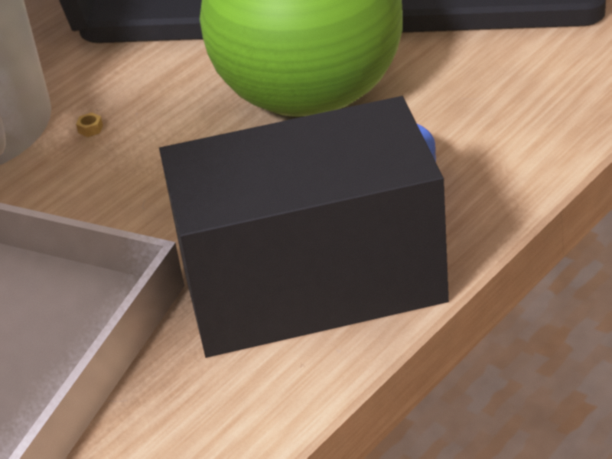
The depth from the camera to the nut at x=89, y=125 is 58.9cm.
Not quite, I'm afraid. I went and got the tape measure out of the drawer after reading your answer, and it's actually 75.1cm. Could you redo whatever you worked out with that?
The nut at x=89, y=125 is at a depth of 75.1cm.
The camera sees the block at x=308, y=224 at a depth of 58.4cm.
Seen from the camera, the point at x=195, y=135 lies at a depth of 74.6cm.
